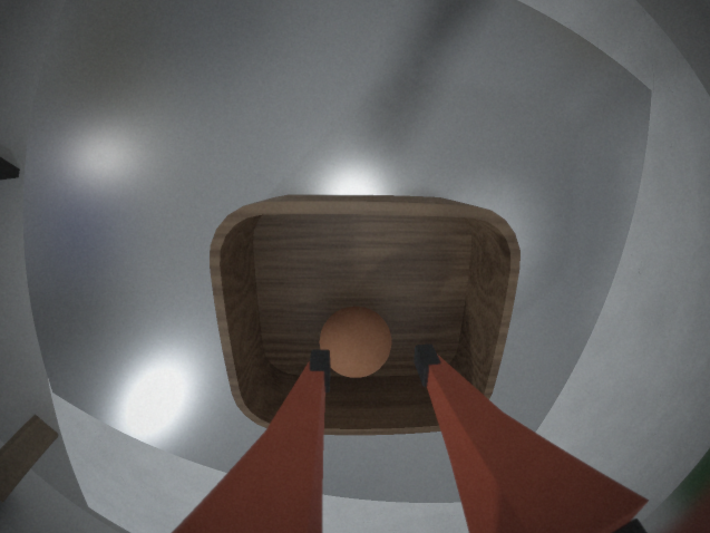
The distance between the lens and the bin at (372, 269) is 7.1 inches.
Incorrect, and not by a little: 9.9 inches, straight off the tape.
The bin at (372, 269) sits 9.9 inches from the camera.
